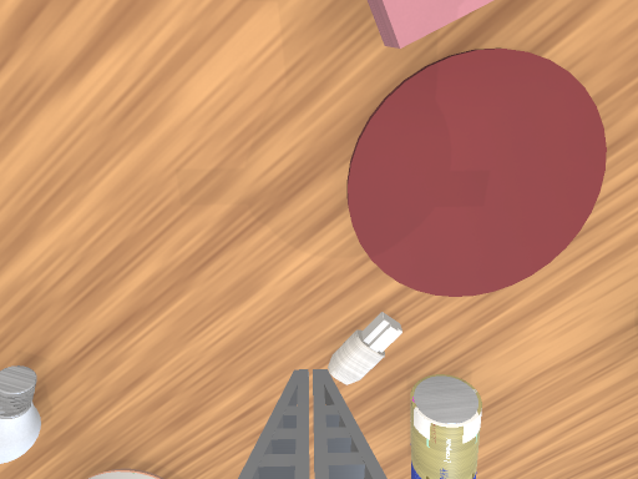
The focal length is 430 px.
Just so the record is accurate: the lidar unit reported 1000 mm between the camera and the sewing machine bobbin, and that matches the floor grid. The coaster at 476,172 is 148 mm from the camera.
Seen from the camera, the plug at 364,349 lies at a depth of 171 mm.
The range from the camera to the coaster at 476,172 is 148 mm.
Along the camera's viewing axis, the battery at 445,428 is 166 mm out.
